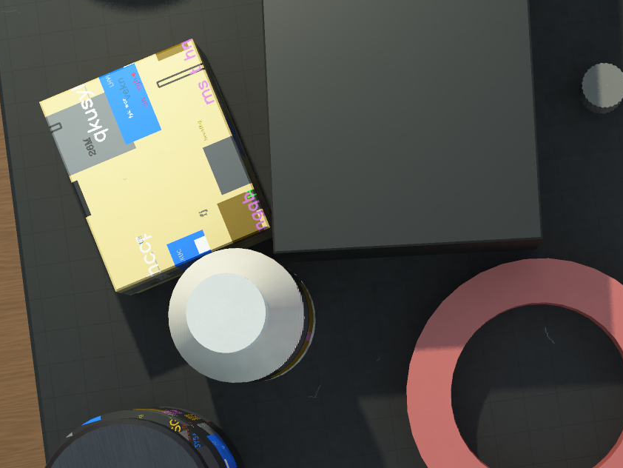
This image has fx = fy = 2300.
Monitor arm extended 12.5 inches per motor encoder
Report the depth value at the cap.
About 37.9 inches.
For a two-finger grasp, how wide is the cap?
About 0.7 inches.
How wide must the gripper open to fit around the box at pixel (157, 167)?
About 2.8 inches.
